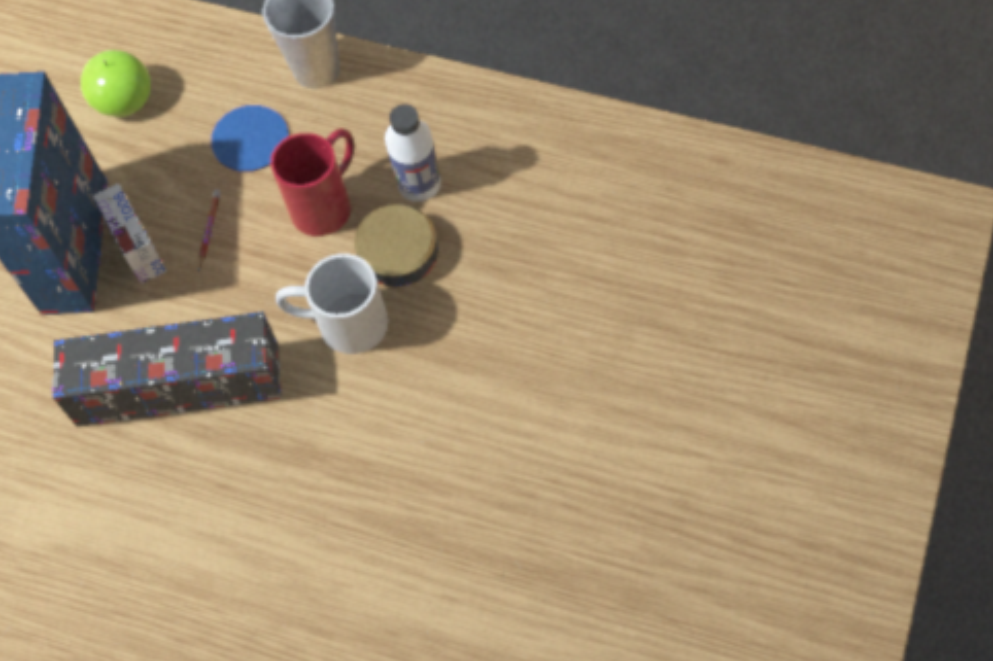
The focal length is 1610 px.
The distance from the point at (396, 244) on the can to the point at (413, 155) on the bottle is 0.09 m.
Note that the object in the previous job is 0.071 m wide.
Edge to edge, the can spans 0.09 m.
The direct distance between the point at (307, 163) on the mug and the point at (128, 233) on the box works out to 0.2 m.
